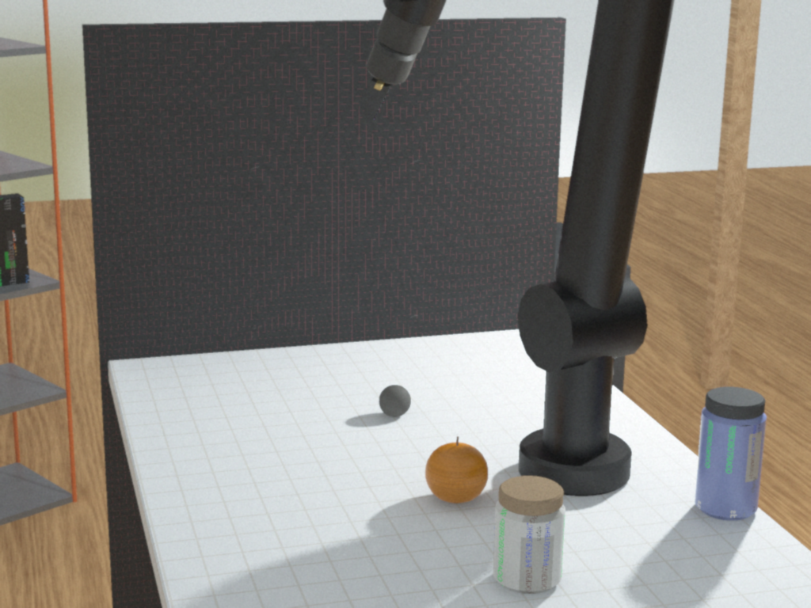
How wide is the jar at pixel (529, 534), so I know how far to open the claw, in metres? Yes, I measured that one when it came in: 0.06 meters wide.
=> 0.06 meters
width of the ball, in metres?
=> 0.04 meters
